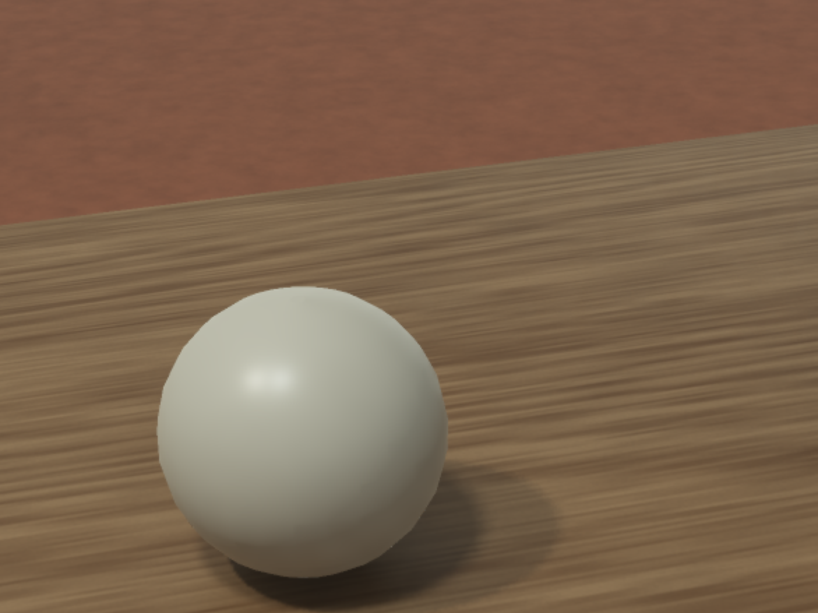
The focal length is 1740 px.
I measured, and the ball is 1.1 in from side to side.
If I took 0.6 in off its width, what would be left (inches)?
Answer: 0.5 in
